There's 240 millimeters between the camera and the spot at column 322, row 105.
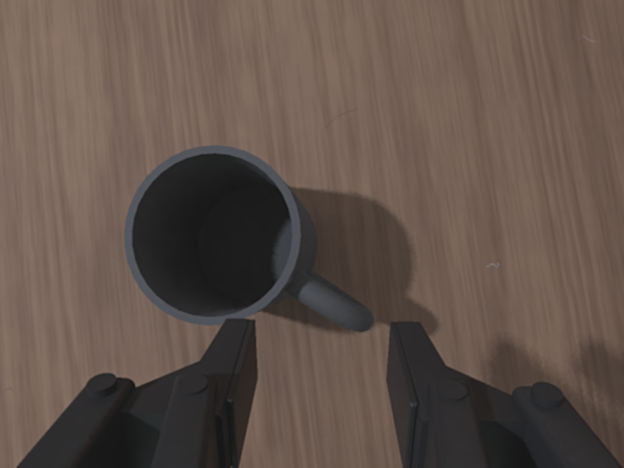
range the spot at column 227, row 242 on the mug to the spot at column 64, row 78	131 millimeters
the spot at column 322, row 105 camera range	240 millimeters
